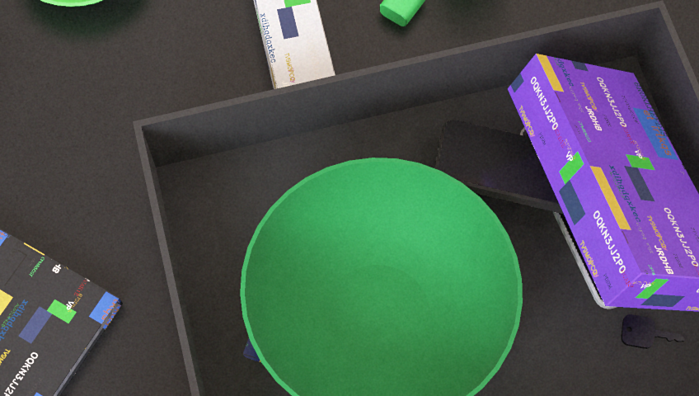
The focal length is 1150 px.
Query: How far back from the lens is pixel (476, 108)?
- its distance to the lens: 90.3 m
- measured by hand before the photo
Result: Roughly 90.3 centimetres. The 90.3 m figure must have the wrong number or unit.
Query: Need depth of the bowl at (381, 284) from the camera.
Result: 84.2 centimetres
